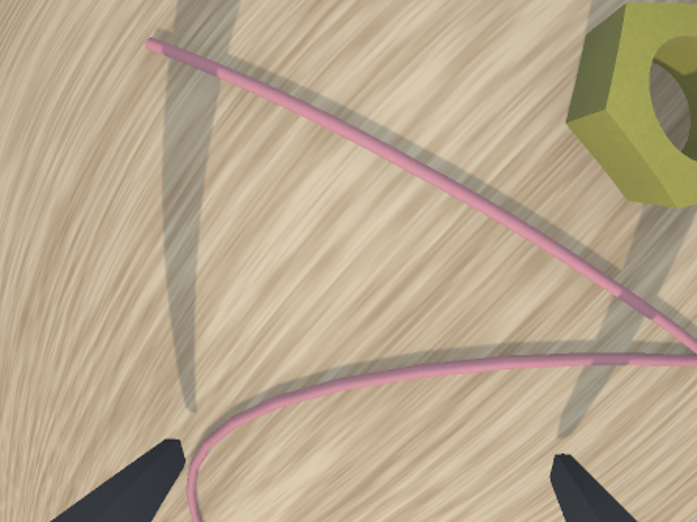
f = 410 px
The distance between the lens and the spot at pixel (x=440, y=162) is 8.1 centimeters.
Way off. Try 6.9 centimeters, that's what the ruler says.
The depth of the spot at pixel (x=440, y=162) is 6.9 centimeters.
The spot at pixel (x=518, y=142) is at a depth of 6.6 centimeters.
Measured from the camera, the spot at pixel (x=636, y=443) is 7.2 centimeters away.
